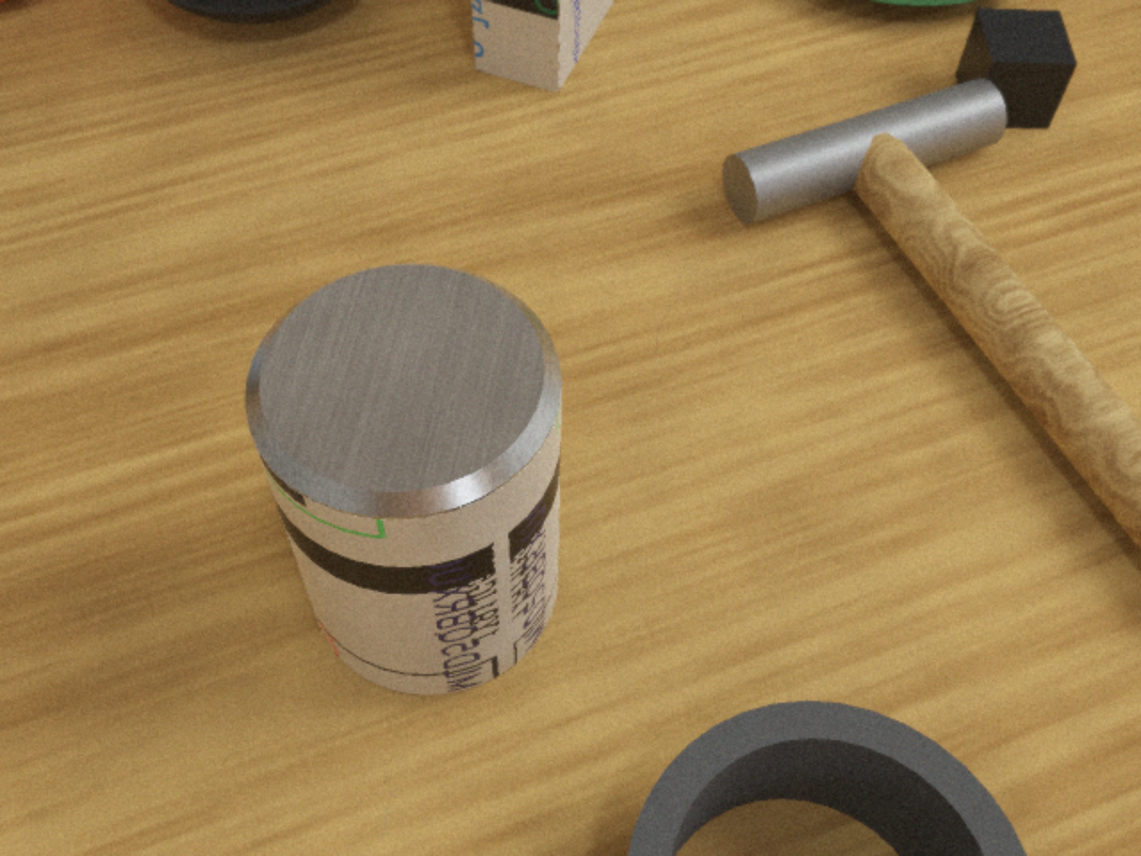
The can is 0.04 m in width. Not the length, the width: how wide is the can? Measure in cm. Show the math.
Physical size = 4.0 cm (given)
So the width is 4.0 cm.
